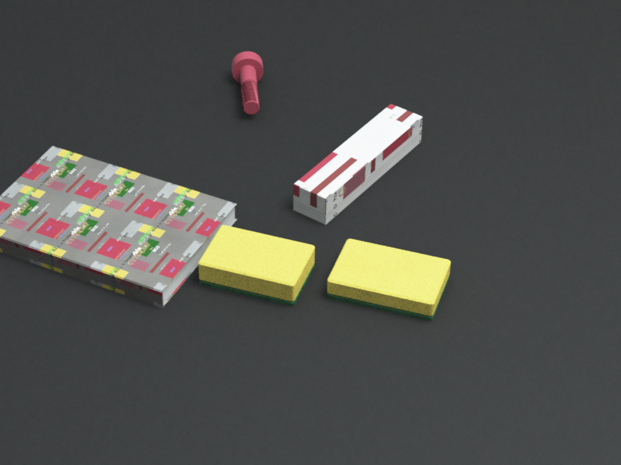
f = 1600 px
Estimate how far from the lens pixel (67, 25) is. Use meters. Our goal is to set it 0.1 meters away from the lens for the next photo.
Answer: 2.06 meters
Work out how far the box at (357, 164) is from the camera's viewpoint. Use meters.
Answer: 1.77 meters
